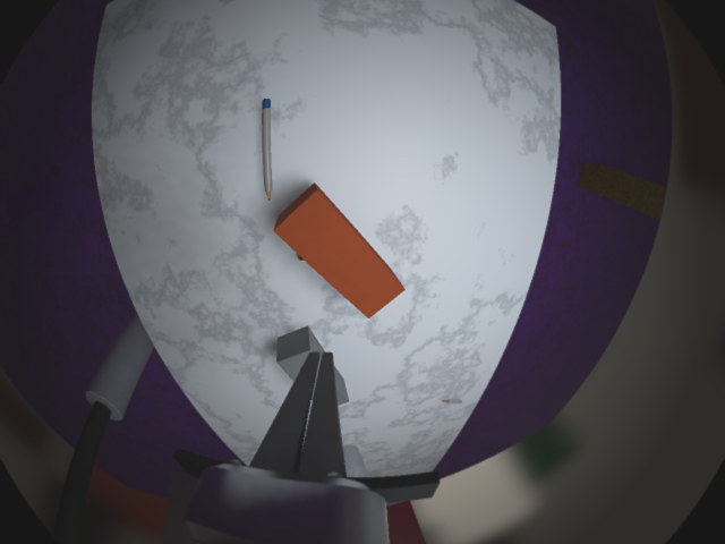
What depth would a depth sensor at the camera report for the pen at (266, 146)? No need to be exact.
~0.17 m
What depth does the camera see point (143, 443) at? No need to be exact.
~1.3 m
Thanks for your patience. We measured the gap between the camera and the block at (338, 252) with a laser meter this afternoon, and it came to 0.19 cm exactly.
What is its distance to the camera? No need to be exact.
It looks closer to 0.19 m, so I'd double-check that 0.19 cm.
